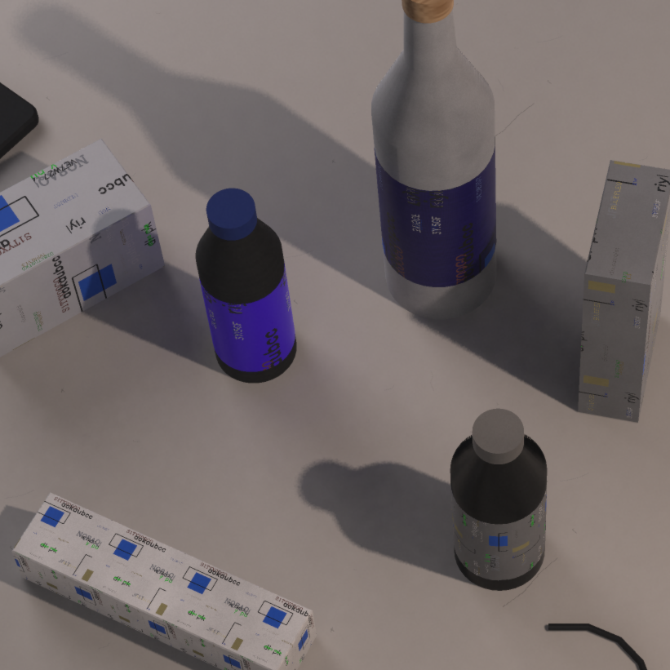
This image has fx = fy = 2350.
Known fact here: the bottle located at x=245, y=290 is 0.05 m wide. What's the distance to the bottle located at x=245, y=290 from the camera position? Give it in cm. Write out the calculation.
Physical size ≈ 5.0 cm, as given
Edge pixels: (202, 292), (286, 278)
Size in the image = √((286 − 202)² + (292 − 278)²) = 85 px
Distance = focal length × physical size / size in the image = 2350 × 5.0 / 85 = 138.2 cm
